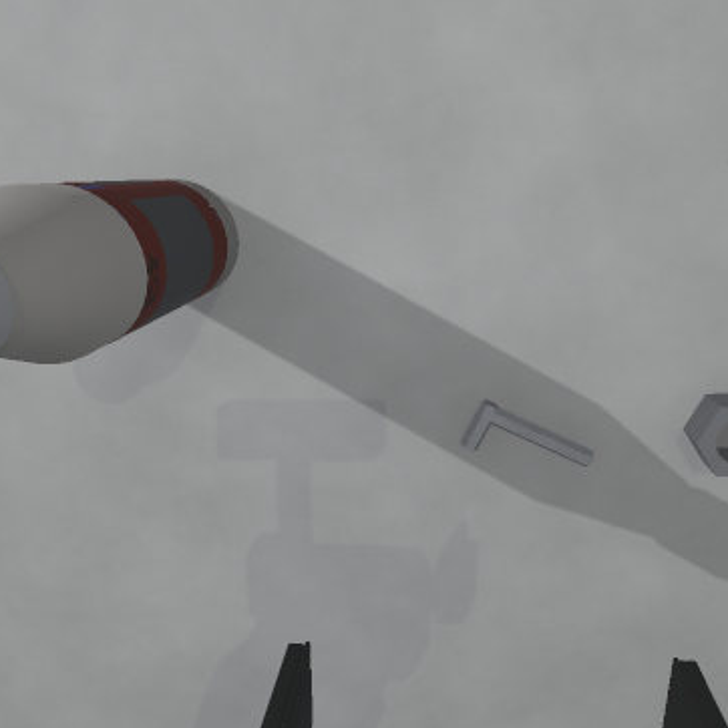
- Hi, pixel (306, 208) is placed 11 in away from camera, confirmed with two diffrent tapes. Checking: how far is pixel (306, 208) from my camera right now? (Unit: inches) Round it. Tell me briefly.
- The camera is 11 in from pixel (306, 208).
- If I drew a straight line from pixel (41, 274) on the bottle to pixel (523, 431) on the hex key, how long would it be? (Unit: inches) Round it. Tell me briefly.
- I get 8 in.
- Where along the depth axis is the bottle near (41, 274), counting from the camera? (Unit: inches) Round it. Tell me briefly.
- 7 in.
